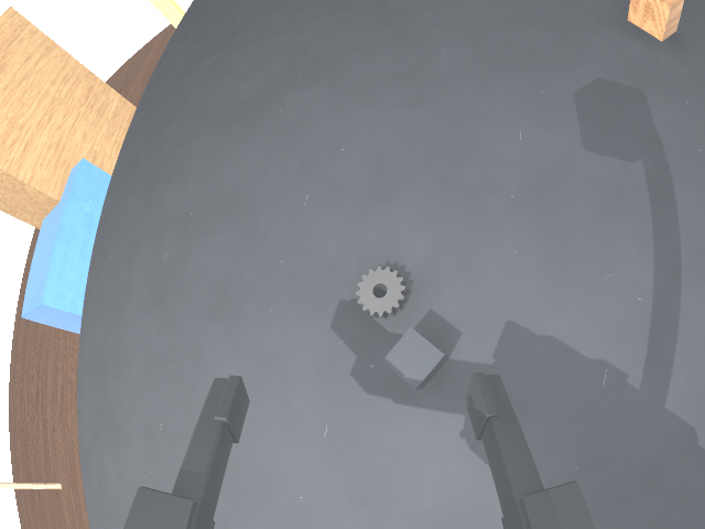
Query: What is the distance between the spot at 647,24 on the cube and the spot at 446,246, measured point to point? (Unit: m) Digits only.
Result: 0.339
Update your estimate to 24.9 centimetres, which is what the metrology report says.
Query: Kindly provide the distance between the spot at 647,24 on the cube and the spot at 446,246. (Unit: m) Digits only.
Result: 0.249
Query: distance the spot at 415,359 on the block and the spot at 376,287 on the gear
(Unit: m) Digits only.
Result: 0.043
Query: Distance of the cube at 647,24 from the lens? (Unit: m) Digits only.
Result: 0.14
